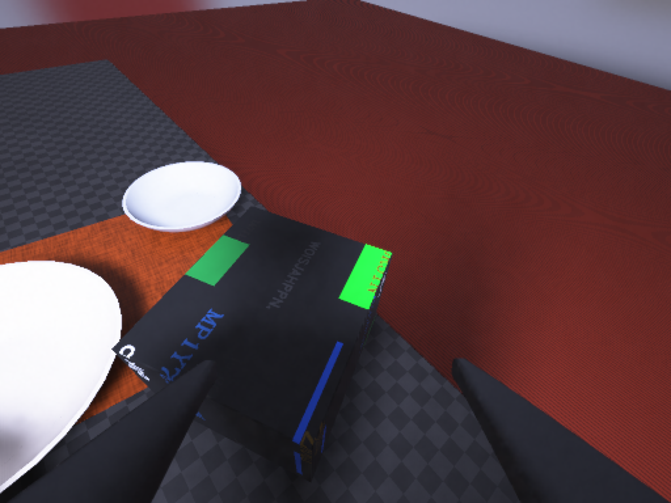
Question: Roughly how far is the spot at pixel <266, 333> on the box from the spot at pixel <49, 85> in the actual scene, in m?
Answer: 0.684 meters

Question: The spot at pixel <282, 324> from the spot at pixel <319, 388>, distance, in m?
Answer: 0.039 meters

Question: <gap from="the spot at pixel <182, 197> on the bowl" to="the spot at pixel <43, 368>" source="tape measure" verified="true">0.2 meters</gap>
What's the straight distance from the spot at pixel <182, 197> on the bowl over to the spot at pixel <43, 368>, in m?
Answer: 0.2 meters

